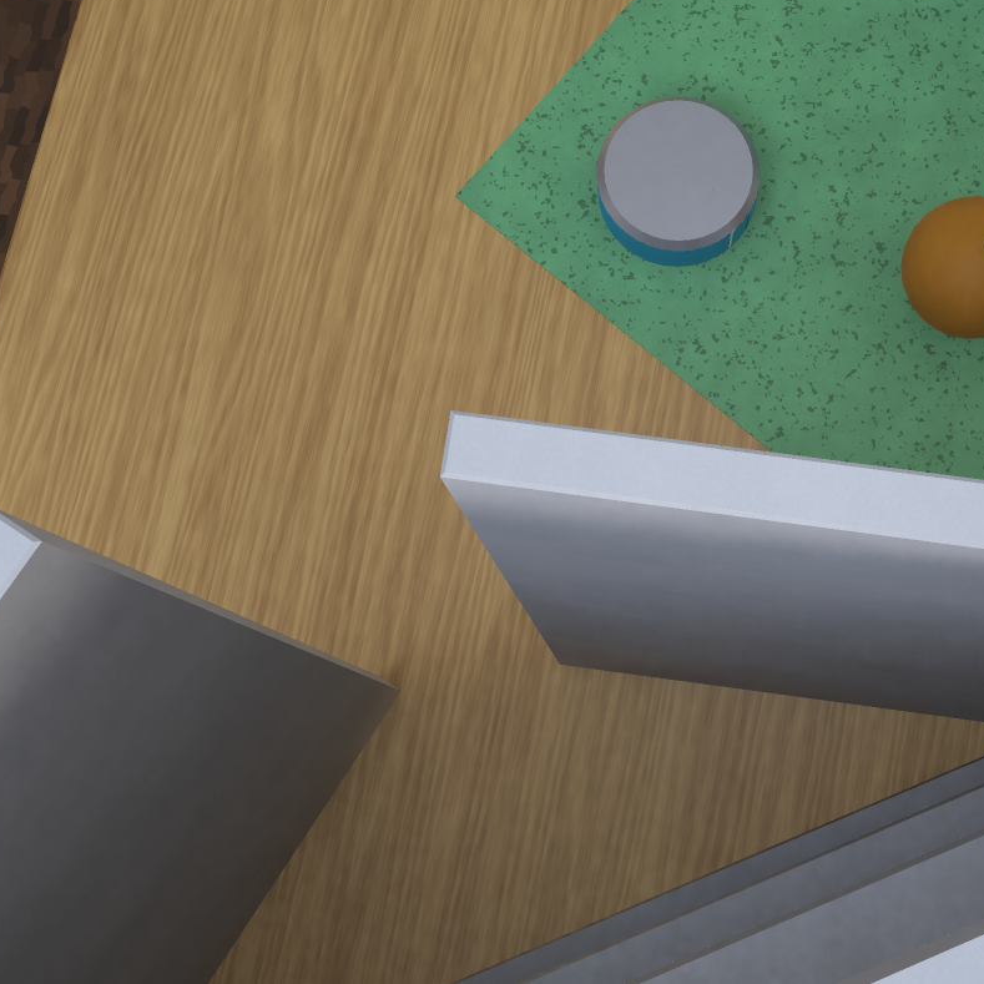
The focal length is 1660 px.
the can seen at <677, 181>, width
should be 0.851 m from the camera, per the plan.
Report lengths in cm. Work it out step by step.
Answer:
Depth ≈ 85.9 cm
Edge pixels: (596, 172), (757, 190)
Span in the image = √((757 − 596)² + (190 − 172)²) = 162 px
Actual span = depth × span in the image / focal length = 85.9 × 162 / 1660 = 8.4 cm
